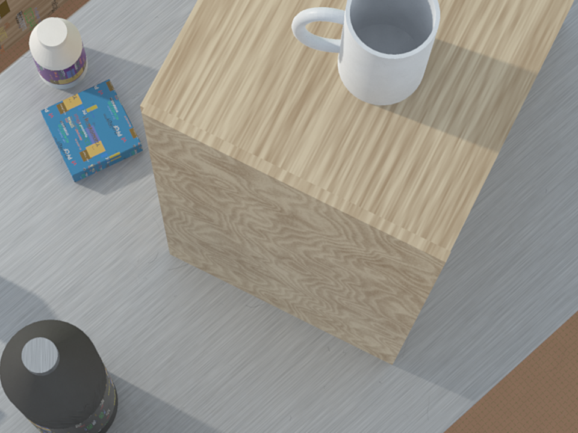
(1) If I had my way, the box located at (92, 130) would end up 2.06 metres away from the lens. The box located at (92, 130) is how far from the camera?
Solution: About 1.86 metres
